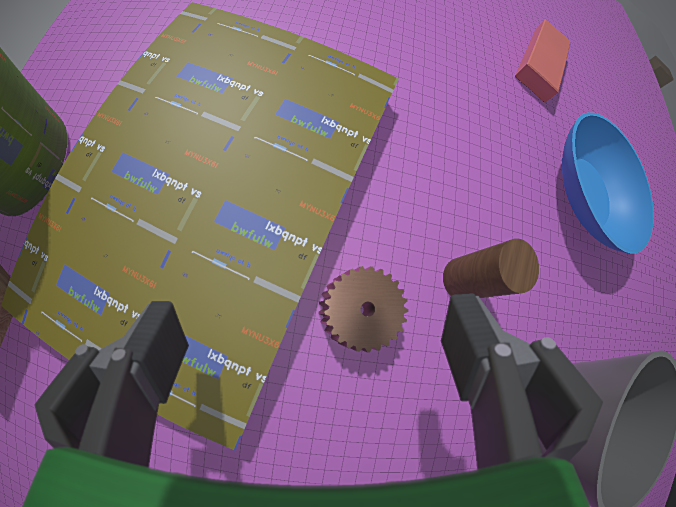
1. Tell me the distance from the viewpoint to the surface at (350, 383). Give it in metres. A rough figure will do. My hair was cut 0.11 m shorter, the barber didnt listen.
0.17
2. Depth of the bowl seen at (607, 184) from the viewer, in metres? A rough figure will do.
0.23
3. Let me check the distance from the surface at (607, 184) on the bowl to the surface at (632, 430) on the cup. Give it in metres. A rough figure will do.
0.21
